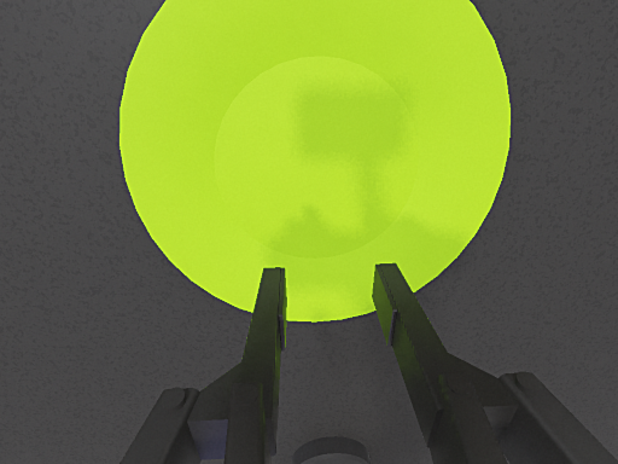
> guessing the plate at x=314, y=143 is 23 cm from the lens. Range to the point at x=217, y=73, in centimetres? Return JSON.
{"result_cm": 17}
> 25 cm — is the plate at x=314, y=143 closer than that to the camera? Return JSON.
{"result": true}
